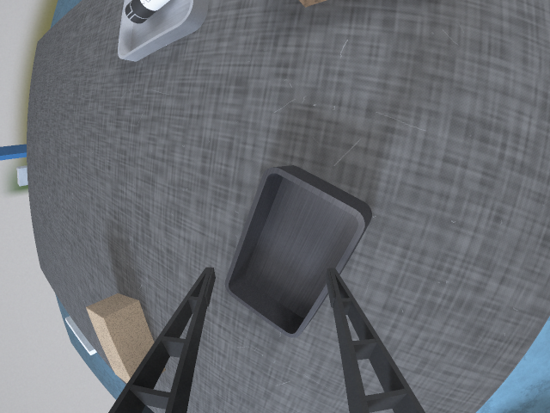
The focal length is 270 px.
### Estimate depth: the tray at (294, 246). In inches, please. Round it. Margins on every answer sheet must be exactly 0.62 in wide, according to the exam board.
Approximately 8 in.

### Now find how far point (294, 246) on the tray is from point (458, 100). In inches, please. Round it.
Approximately 6 in.

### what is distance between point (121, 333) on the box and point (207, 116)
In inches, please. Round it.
Approximately 13 in.

